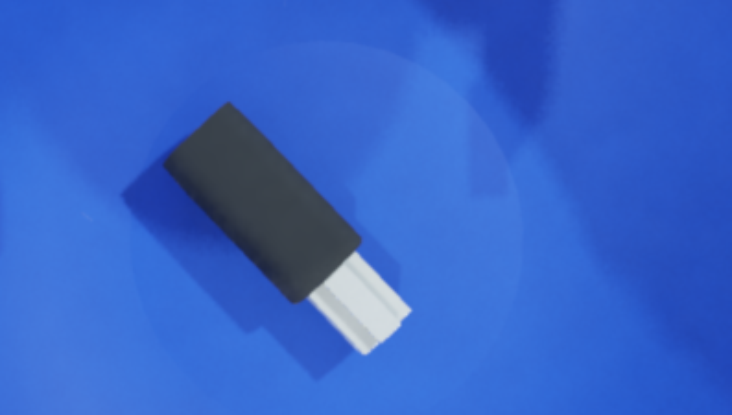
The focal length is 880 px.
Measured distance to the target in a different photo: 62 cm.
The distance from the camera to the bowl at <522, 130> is 17.9 cm.
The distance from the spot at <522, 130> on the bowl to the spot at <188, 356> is 7.8 cm.
